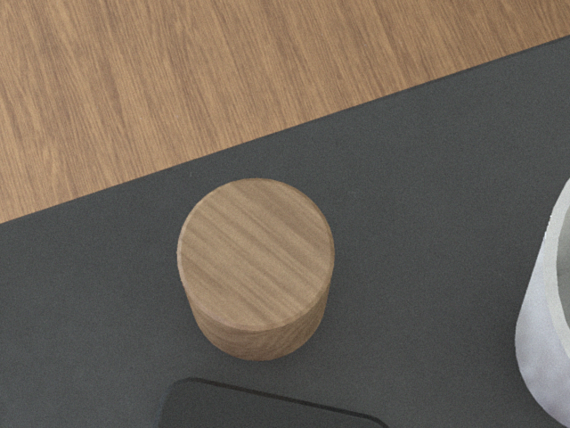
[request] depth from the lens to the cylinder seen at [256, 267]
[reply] Around 0.293 meters.
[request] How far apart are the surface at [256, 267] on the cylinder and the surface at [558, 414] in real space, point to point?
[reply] 0.099 meters or so.
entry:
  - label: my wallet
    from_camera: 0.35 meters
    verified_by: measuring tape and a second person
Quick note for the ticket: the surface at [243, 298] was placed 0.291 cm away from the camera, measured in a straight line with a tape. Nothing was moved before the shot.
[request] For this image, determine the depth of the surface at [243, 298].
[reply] About 0.291 meters, going by the photo. Is 0.291 cm a typo?
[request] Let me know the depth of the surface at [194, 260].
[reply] The surface at [194, 260] sits about 0.293 meters away.
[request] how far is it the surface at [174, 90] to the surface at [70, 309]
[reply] It comes to 0.969 meters.
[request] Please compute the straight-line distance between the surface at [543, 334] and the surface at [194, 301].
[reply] 0.09 meters or so.
